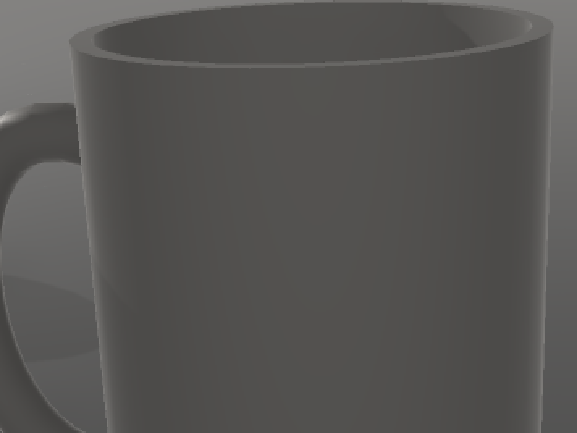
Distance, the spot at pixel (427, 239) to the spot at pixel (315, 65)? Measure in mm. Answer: Around 27 mm.
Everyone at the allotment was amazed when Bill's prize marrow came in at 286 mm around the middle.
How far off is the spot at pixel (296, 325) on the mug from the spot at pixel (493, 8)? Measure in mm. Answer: Around 68 mm.
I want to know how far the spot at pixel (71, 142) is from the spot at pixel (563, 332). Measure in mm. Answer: Around 183 mm.
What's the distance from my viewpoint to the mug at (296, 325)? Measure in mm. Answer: Around 156 mm.
